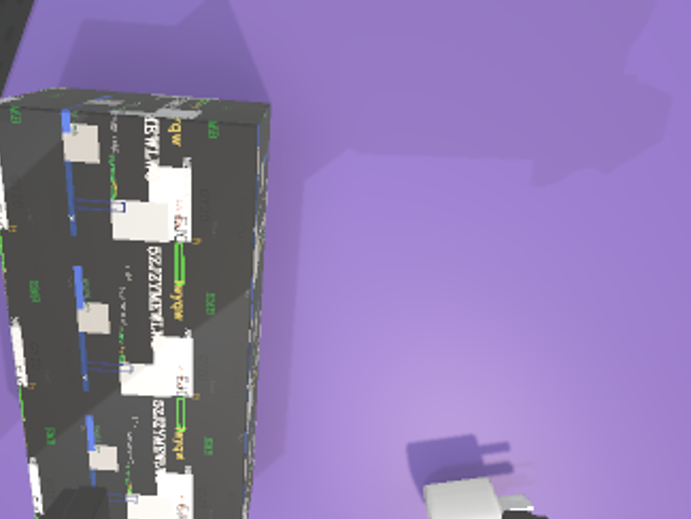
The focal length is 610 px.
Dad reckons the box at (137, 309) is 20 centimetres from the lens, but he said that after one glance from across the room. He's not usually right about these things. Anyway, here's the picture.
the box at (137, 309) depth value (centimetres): 21.8
